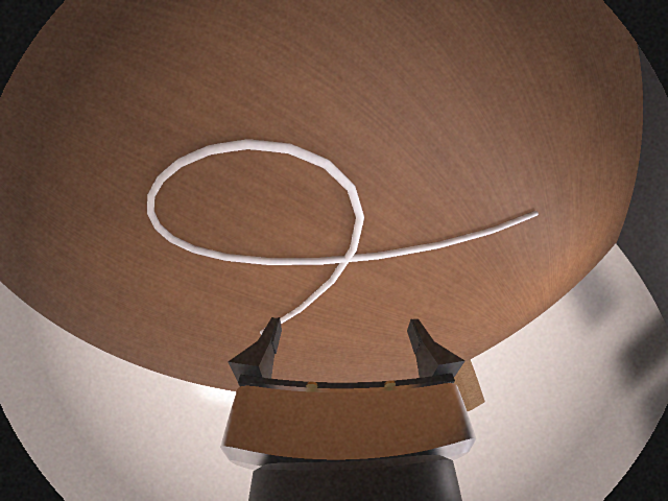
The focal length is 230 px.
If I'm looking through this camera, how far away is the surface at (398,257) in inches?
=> 8
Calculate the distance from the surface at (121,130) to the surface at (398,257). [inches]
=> 10
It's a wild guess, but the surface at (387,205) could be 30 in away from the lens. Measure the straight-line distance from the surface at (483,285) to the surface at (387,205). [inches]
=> 9
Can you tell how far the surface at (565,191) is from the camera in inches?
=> 7
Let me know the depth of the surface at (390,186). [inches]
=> 6
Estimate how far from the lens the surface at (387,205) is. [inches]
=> 7
